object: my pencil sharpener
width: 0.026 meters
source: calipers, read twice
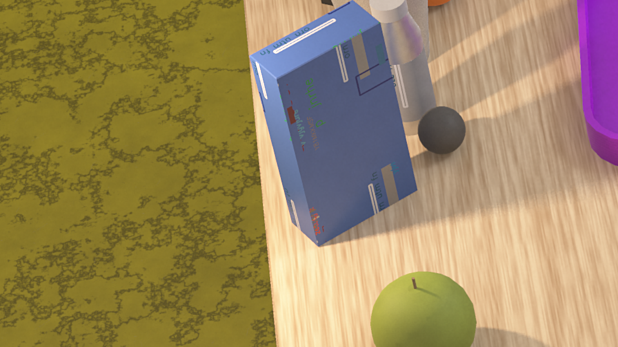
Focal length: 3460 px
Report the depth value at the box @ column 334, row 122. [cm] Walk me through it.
Real span ≈ 10.6 cm
Endpoints: (271, 139), (398, 107)
Apparent span = √((398 − 271)² + (139 − 107)²) = 131 px
Depth = focal length × real span / apparent span = 3460 × 10.6 / 131 = 280.0 cm
